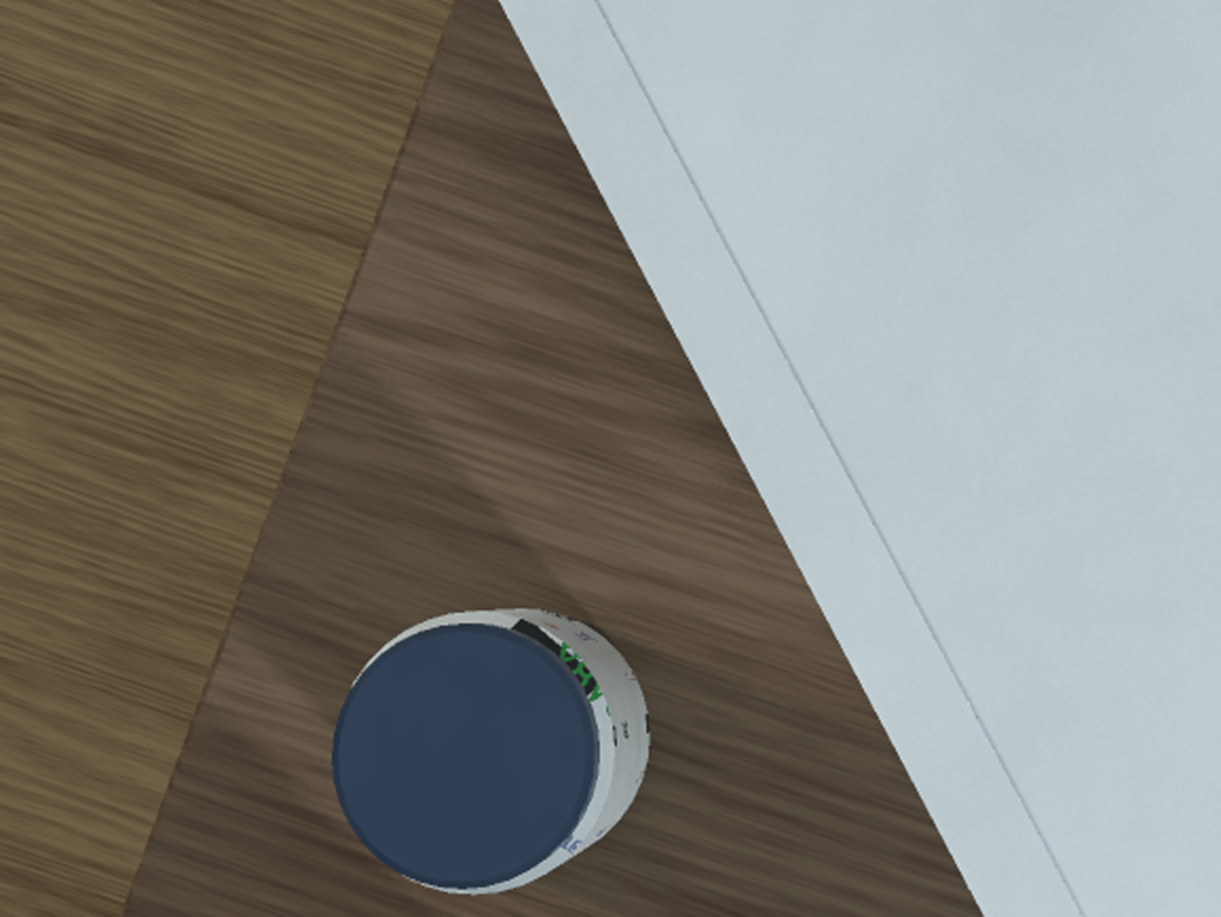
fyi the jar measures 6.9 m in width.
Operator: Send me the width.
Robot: That 6.9 m doesn't fit this picture. I'd estimate 6.9 cm.
